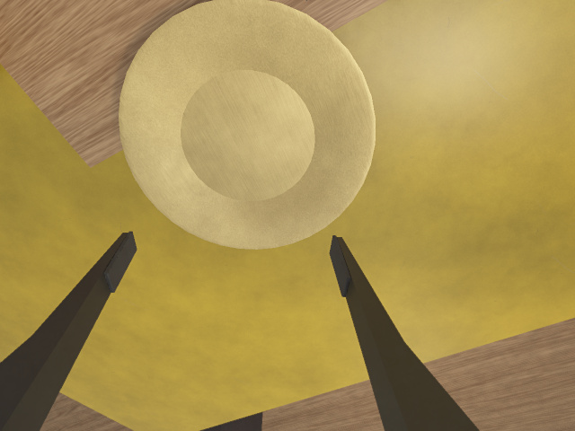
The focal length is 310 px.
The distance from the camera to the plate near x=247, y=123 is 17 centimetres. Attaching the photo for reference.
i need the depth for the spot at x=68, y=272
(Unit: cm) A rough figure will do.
24 centimetres
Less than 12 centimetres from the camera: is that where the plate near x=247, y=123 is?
no
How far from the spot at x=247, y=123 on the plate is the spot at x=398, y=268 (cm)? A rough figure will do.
15 centimetres
